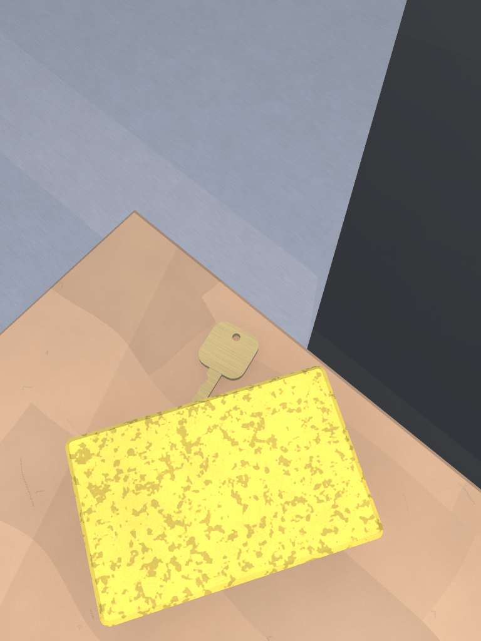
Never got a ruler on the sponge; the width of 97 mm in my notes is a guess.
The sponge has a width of 73 mm.
